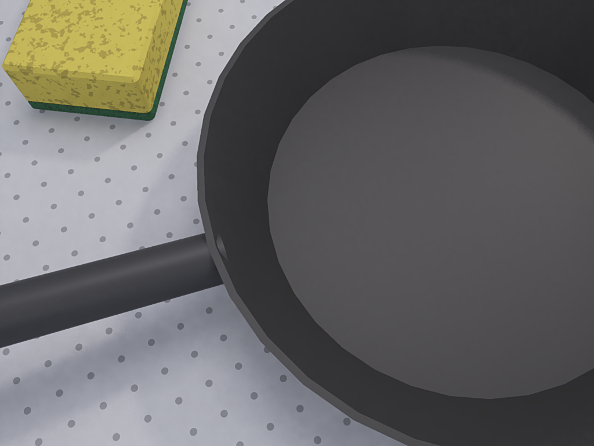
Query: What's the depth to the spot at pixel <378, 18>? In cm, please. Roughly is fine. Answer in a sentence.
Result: The camera depth at the spot at pixel <378, 18> is 29 cm.
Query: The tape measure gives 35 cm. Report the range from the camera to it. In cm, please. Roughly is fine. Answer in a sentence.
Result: The spot at pixel <378, 18> is at a depth of 35 cm.
